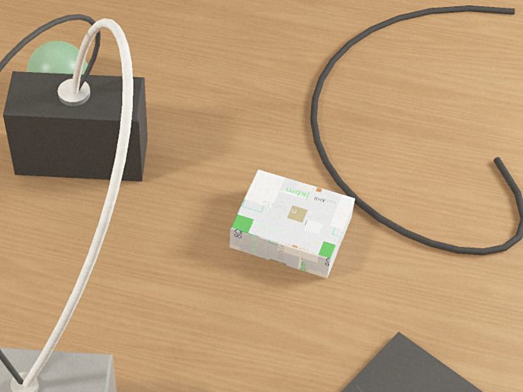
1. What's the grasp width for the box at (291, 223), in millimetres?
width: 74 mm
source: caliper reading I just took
74 mm
